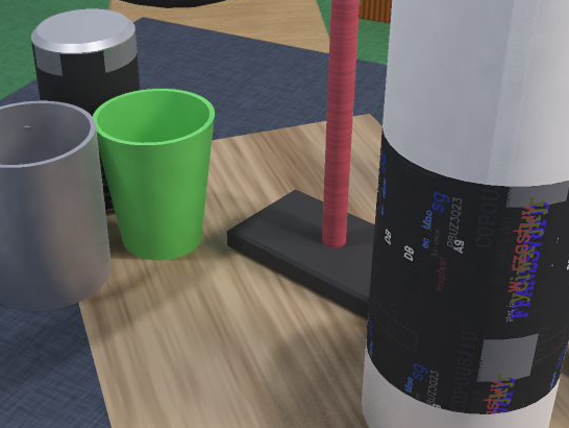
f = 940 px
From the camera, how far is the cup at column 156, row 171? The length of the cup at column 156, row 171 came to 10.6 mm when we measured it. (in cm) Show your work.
10.6 mm can't be right, so I'll go by the picture.
Physical size ~ 10.6 cm
Edge pixels: (153, 89), (153, 259)
Size in the image = 259 - 89 = 170 px
Distance from the camera = focal length * physical size / size in the image = 940 * 10.6 / 170 = 58.6 cm
